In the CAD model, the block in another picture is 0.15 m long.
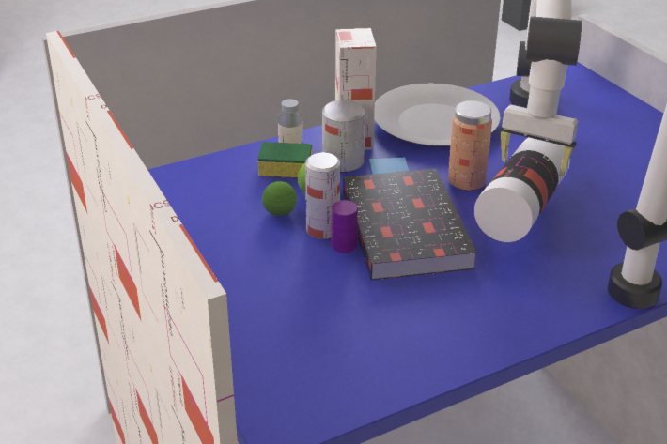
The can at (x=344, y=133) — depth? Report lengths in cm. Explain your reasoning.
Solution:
Physical size ≈ 12.6 cm
Endpoints: (343, 99), (343, 172)
Apparent size = 172 − 99 = 73 px
Focal length ≈ 930 px
Distance from the camera = focal length × physical size ÷ apparent size = 930 × 12.6 ÷ 73 = 160.5 cm
